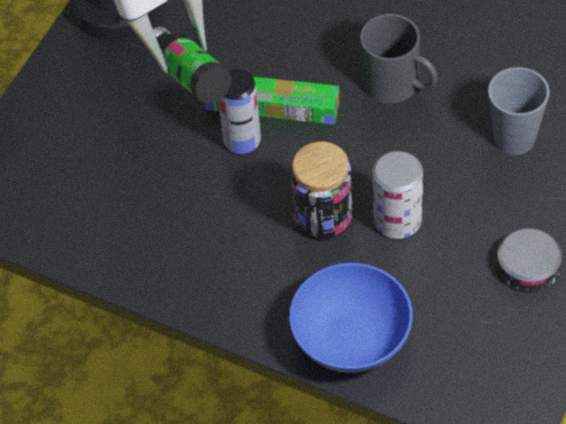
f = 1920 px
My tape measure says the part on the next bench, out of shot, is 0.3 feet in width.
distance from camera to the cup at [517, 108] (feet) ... 8.9
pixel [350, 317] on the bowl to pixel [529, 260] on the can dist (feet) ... 0.8
